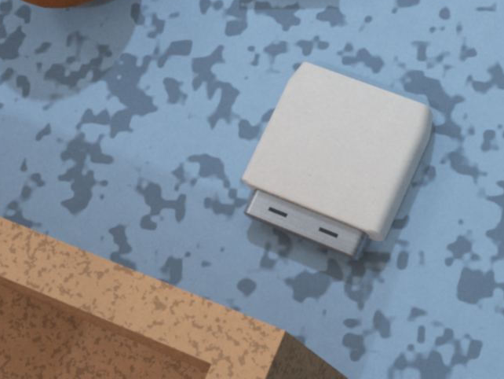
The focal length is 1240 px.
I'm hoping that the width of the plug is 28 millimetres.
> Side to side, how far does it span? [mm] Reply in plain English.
Probably around 41 millimetres.
